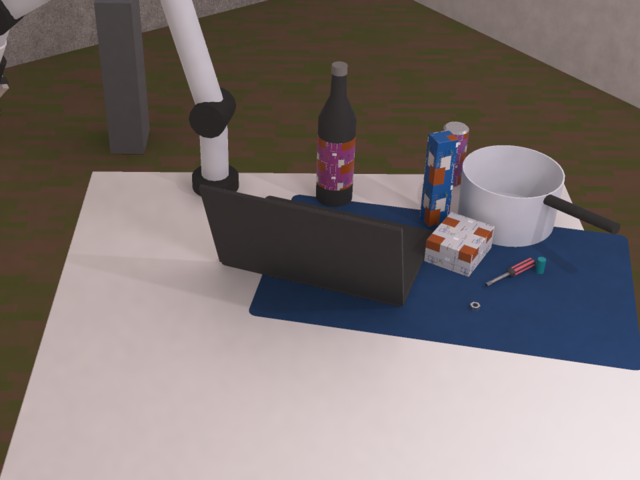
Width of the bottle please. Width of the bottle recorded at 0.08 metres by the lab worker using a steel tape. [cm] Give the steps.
Real size: about 8.0 cm (your figure)
So the width is 8.0 cm.
